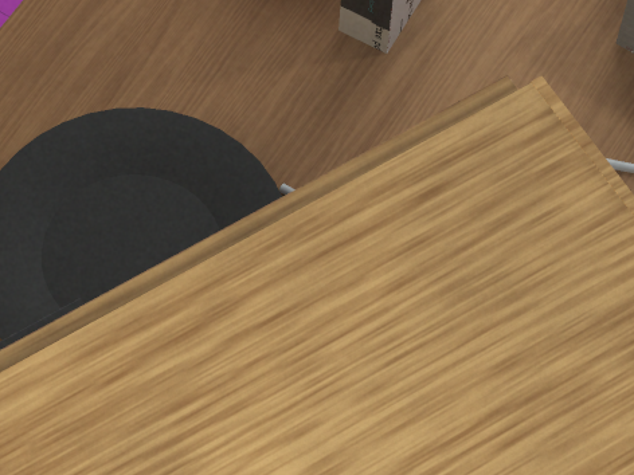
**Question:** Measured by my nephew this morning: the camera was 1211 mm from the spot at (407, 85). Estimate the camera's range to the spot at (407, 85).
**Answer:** 1211 mm

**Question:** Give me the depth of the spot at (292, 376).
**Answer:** About 728 mm

